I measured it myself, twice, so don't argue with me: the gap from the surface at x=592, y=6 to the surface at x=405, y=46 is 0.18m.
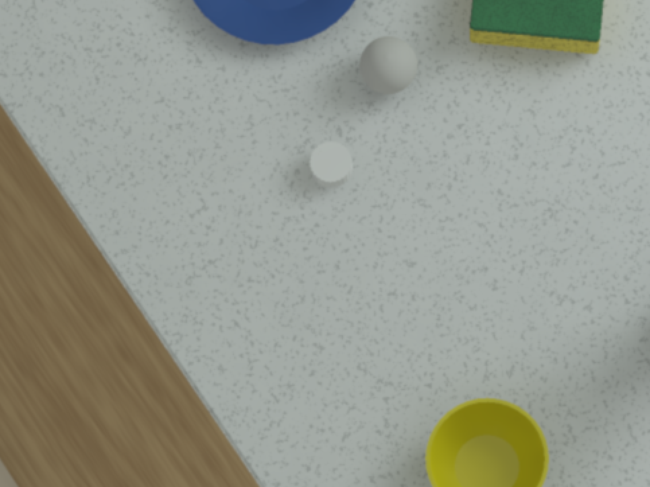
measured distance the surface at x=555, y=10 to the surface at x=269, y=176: 0.31m
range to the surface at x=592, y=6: 3.01m
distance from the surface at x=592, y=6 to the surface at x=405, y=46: 0.18m
